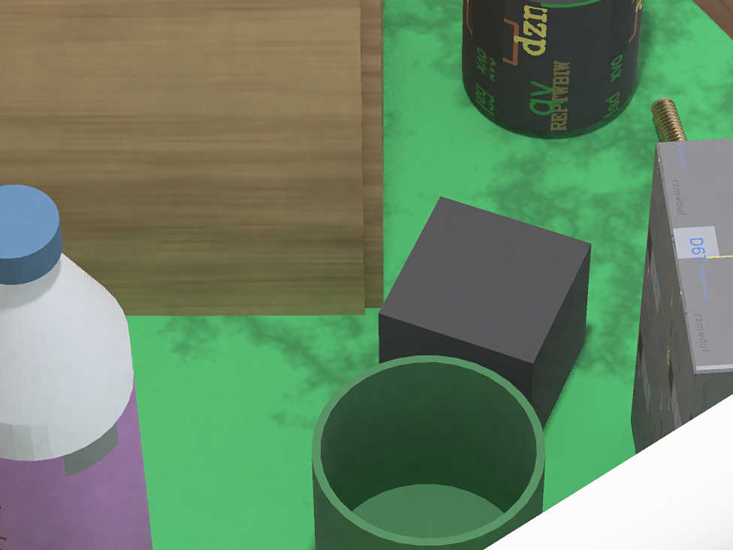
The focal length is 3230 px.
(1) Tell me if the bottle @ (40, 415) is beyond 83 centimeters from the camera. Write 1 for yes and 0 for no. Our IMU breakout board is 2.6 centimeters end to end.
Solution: 1
